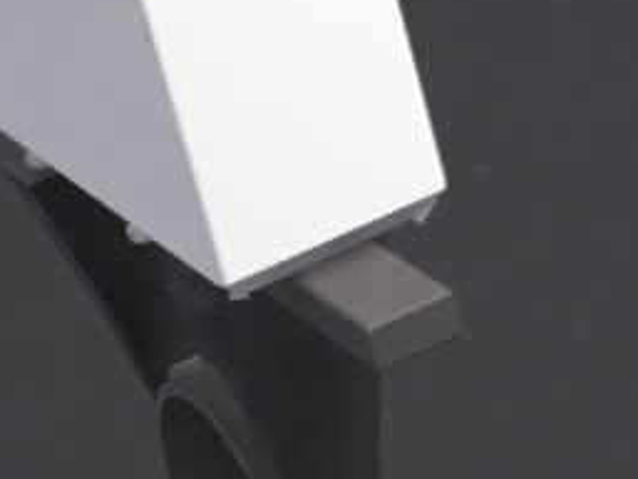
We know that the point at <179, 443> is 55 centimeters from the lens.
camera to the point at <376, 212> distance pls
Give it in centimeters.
Approximately 47 centimeters.
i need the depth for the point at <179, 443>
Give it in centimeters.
55 centimeters.
